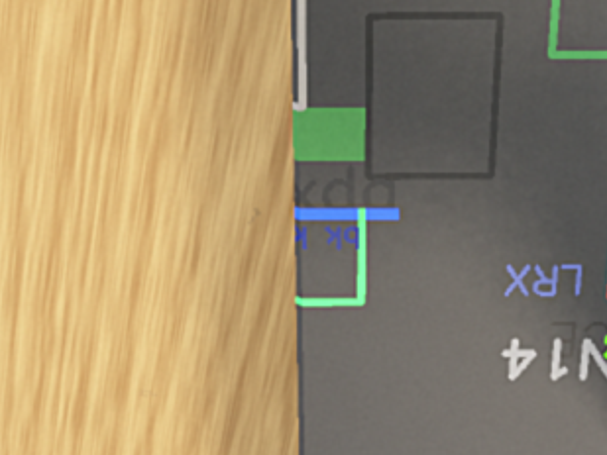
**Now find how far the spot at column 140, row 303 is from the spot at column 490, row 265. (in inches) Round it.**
4 inches

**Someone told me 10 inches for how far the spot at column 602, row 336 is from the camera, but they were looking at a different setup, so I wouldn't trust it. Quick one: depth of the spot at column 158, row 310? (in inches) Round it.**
8 inches

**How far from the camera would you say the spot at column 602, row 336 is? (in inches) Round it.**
5 inches

